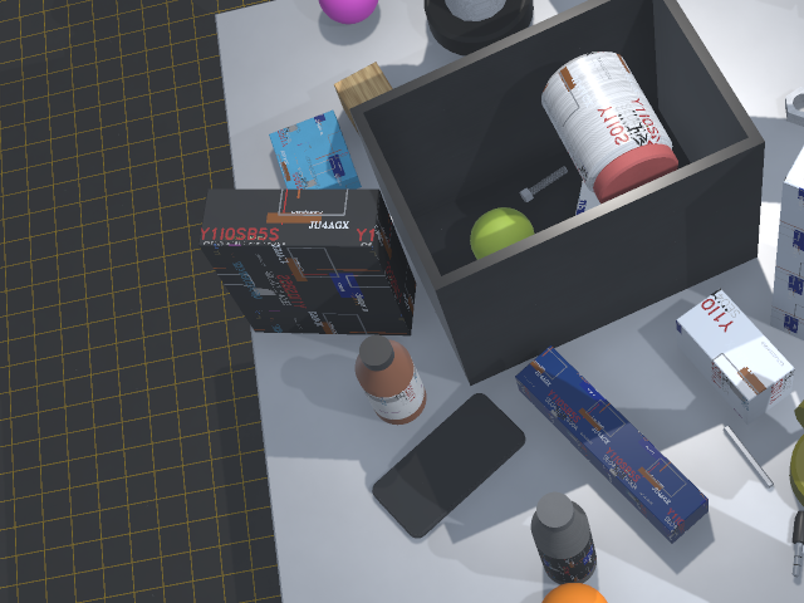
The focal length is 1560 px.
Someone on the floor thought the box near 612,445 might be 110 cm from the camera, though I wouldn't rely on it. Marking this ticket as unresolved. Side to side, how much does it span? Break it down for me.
Distance: about 140.7 cm
Edges: (592, 463), (631, 424)
Size in pixels = sqrt((631 - 592)^2 + (463 - 424)^2) = 55 px
True size = distance * size in pixels / focal length = 140.7 * 55 / 1560 = 5.0 cm
